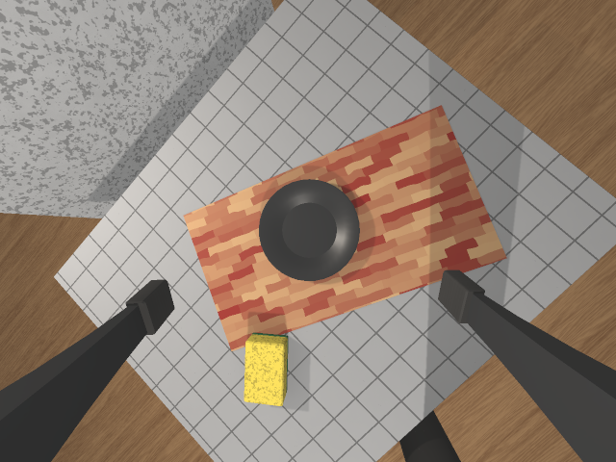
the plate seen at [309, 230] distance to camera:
0.388 m
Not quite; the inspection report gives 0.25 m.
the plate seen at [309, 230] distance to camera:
0.25 m
